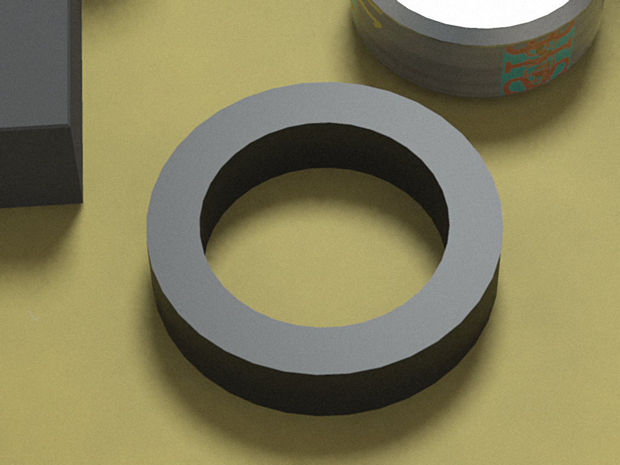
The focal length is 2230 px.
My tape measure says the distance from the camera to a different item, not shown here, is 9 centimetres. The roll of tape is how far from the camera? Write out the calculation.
True size ~ 10.6 cm
Endpoints: (147, 249), (501, 249)
Apparent size = 501 - 147 = 354 px
Distance from the camera = focal length * true size / apparent size = 2230 * 10.6 / 354 = 66.8 cm
